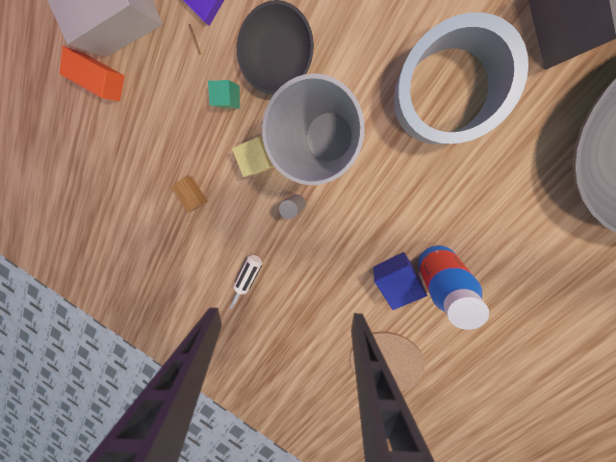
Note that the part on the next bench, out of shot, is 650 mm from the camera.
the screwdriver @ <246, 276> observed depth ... 346 mm
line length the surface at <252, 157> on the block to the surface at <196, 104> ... 108 mm
